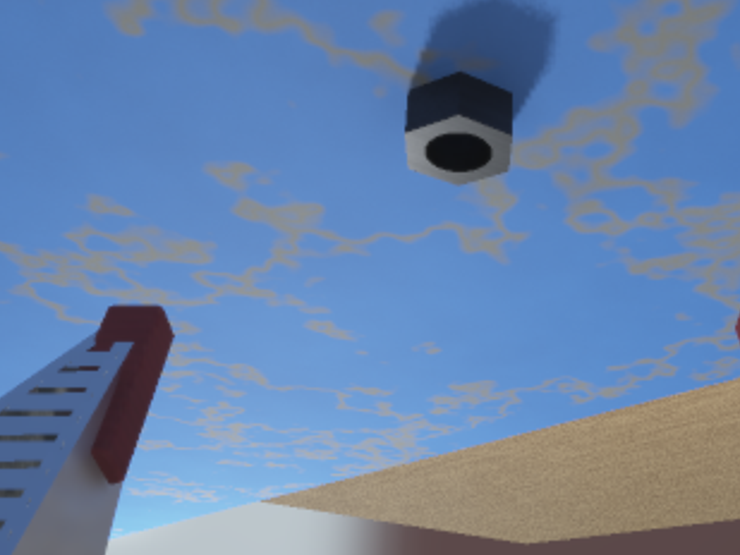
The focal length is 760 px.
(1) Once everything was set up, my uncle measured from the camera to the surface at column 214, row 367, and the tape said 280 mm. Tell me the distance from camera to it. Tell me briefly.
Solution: According to the information above, 280 mm.
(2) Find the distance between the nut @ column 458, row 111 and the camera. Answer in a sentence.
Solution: The depth is 124 mm.
